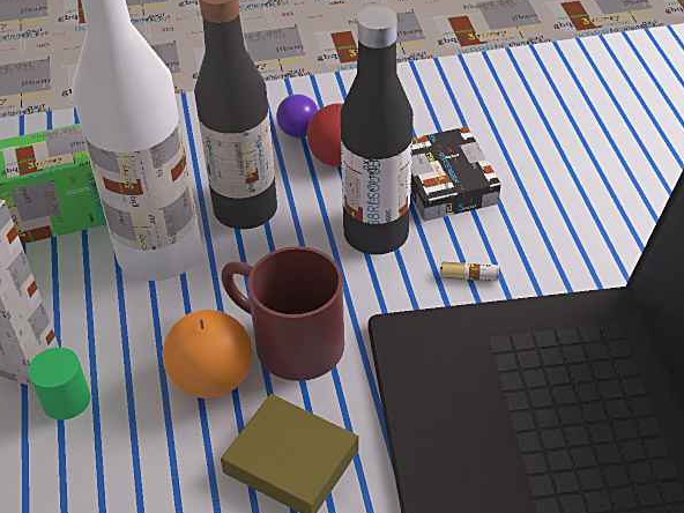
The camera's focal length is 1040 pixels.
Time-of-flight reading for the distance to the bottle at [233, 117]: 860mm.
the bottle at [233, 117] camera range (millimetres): 860
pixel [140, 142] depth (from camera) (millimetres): 802
